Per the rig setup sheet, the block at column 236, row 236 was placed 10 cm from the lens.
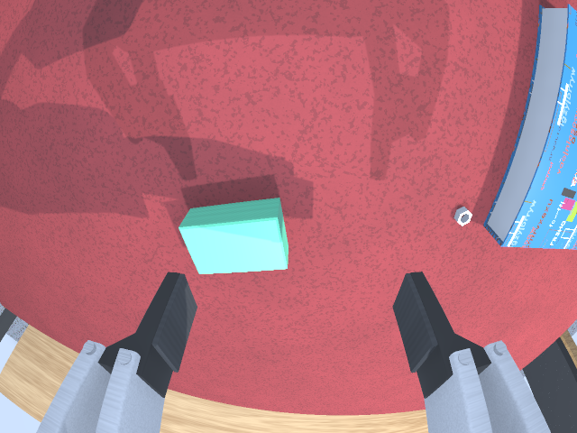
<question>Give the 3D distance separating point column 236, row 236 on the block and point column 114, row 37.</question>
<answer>around 9.7 cm</answer>
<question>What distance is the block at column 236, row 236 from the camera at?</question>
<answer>10 cm</answer>
